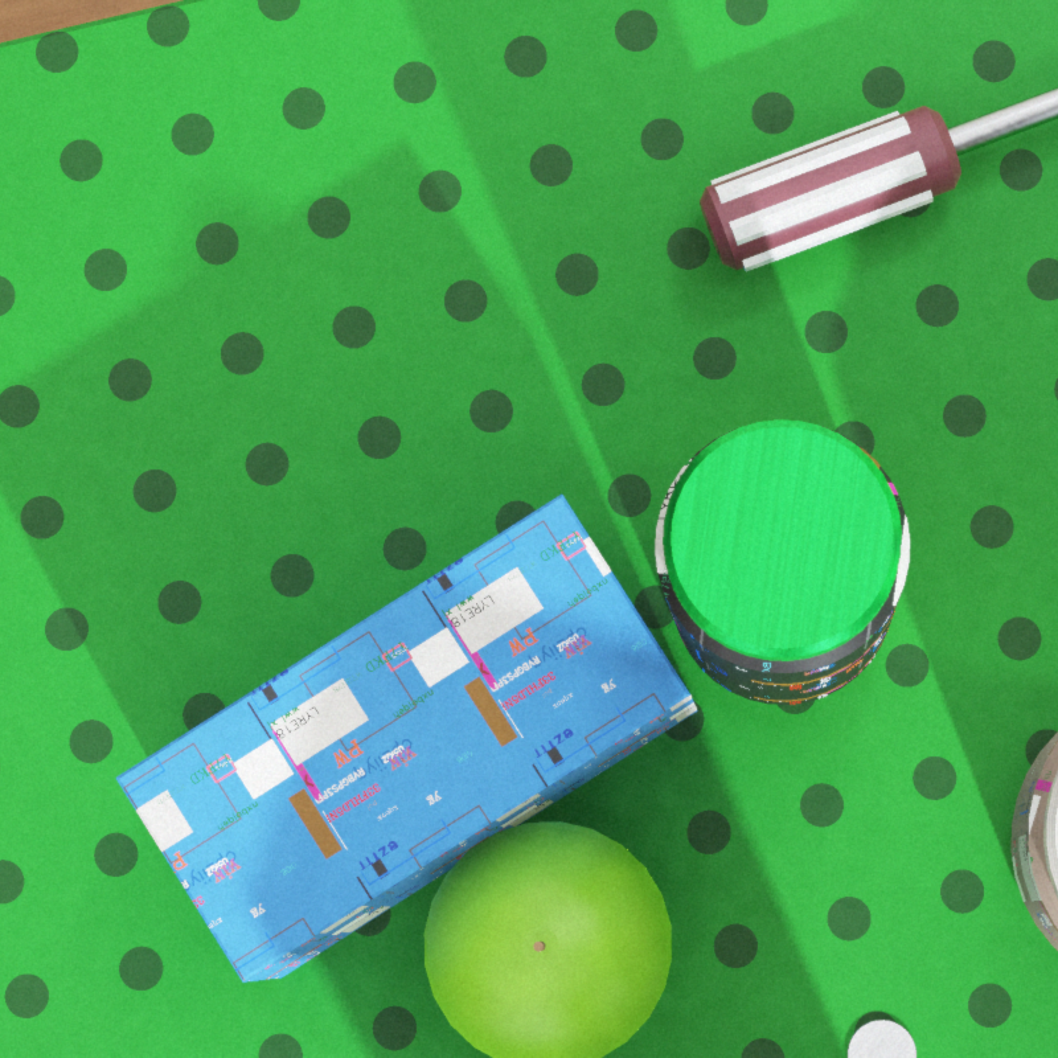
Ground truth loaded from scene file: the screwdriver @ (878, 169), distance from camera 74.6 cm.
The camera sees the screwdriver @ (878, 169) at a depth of 74.6 cm.
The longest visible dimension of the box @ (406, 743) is 10 cm.
